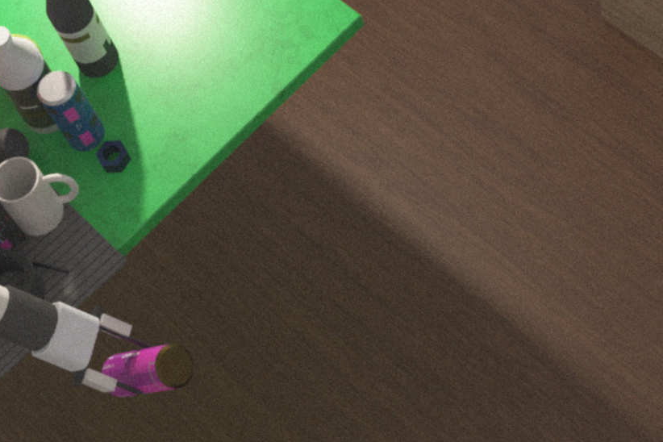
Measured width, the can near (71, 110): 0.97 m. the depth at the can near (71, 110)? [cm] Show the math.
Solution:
0.97 m can't be right, so I'll go by the picture.
True size ≈ 5.1 cm
Opposite edges: (55, 121), (87, 100)
Size in the image = √((87 − 55)² + (121 − 100)²) = 38 px
Focal length ≈ 1780 px
Depth = focal length × true size / size in the image = 1780 × 5.1 / 38 = 238.9 cm
